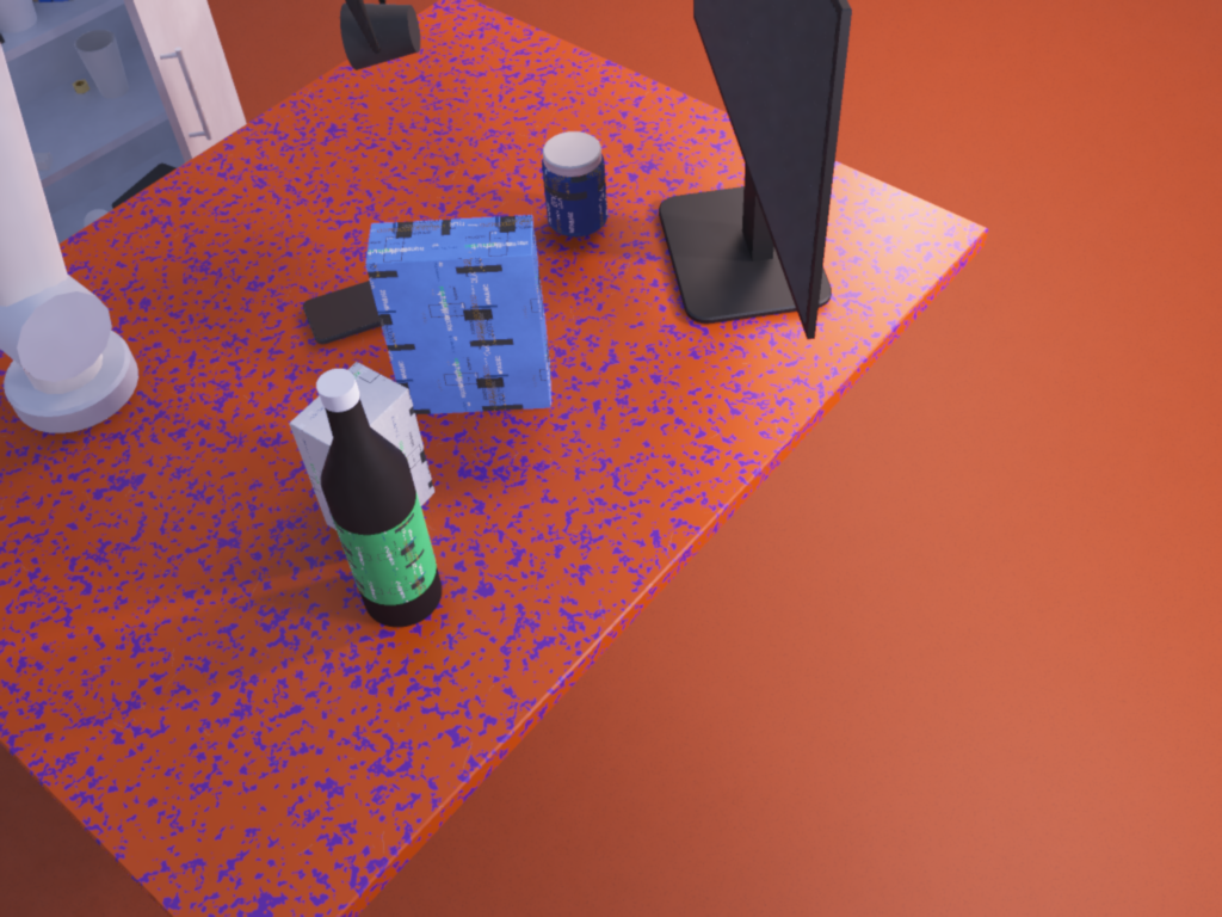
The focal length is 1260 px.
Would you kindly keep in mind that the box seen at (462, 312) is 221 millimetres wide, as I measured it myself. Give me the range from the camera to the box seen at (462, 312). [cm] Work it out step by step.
Physical size = 22.1 cm (as stated)
Edge pixels: (381, 319), (543, 311)
Apparent size = √((543 - 381)² + (319 - 311)²) = 162 px
Distance = focal length · physical size / apparent size = 1260 · 22.1 / 162 = 171.9 cm
